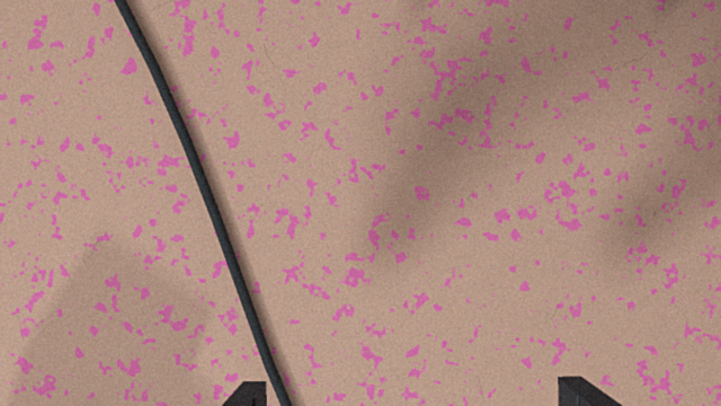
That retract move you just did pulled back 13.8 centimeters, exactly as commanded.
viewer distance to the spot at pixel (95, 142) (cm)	22.9
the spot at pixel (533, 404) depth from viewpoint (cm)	22.7
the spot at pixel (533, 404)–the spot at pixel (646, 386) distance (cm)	4.2
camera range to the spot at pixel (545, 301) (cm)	22.6
